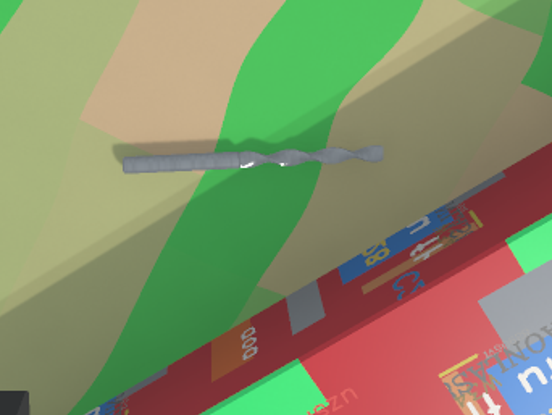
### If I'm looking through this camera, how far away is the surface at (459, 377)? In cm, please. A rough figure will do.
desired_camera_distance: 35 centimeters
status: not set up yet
20 centimeters

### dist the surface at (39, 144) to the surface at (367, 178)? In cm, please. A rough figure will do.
7 centimeters

